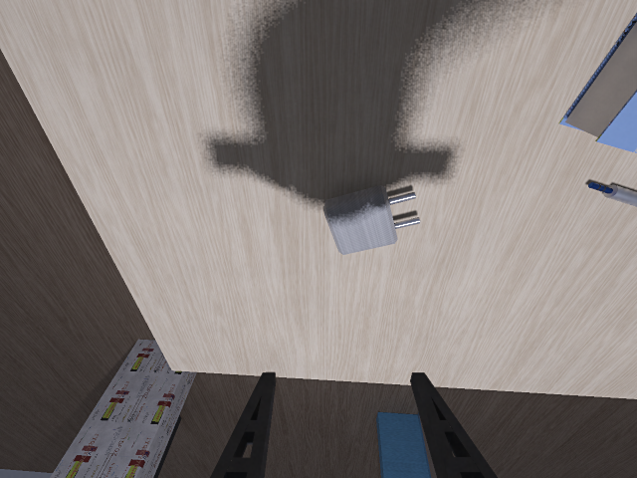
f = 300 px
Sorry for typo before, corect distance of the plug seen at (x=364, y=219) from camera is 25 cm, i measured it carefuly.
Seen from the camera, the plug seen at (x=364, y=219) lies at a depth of 25 cm.
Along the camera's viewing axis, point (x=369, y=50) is 19.9 cm out.
